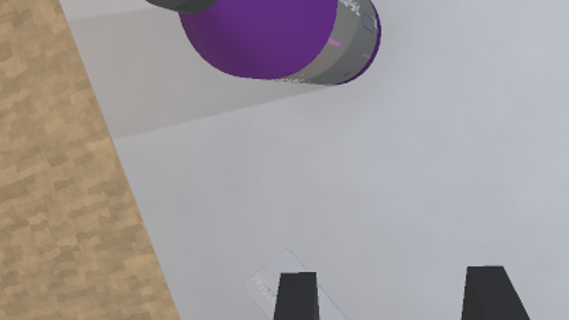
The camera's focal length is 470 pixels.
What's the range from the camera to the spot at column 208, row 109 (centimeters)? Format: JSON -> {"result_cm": 37.7}
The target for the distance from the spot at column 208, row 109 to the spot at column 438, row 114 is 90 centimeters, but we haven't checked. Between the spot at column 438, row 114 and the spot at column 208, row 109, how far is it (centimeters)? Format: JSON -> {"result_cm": 17.5}
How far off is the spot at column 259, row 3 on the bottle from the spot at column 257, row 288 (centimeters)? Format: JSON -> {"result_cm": 25.9}
